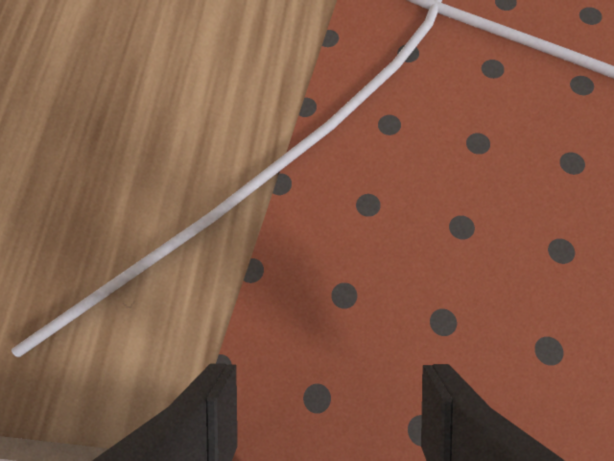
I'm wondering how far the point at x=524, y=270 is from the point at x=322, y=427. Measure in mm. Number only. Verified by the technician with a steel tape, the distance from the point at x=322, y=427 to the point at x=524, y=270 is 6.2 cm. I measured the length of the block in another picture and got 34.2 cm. 62
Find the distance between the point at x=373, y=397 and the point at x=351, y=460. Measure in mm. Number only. 14
